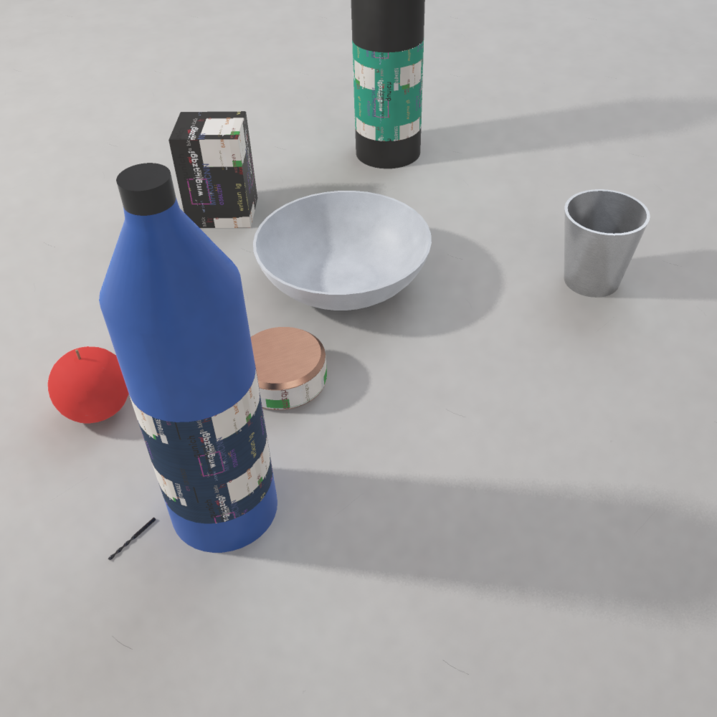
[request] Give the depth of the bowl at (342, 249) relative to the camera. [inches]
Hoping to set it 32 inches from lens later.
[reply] approximately 35.4 inches
